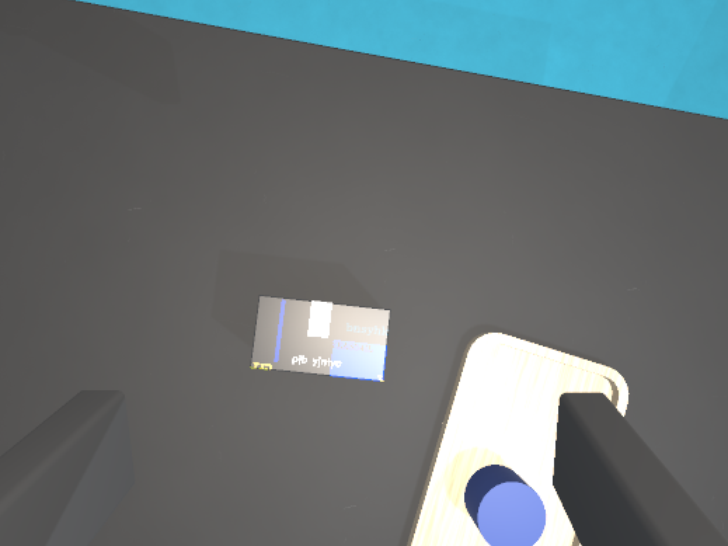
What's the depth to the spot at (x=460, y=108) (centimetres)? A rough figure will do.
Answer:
40 cm
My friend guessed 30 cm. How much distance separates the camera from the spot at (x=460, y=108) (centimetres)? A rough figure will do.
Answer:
40 cm
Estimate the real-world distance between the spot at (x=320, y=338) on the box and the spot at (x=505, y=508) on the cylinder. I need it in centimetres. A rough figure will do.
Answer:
16 cm
